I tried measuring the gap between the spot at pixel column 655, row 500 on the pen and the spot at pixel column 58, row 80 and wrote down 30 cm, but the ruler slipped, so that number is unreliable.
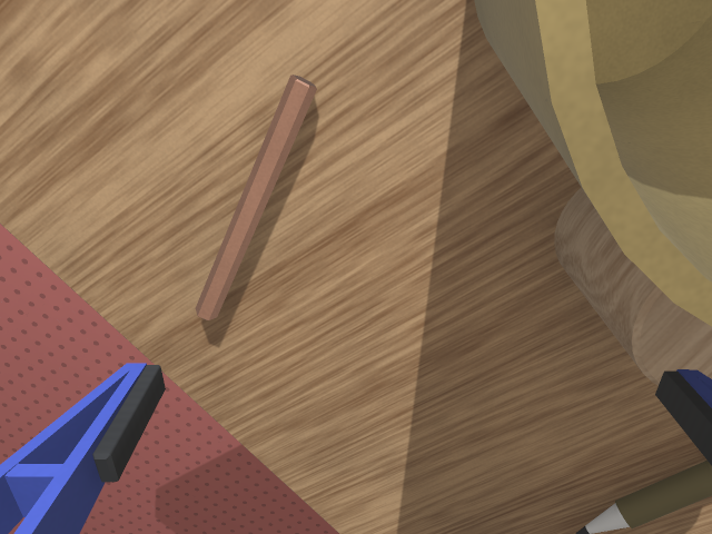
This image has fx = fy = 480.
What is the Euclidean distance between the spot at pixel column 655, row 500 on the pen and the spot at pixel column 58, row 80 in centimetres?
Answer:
~22 cm
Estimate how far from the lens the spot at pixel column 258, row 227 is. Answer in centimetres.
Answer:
~13.1 cm
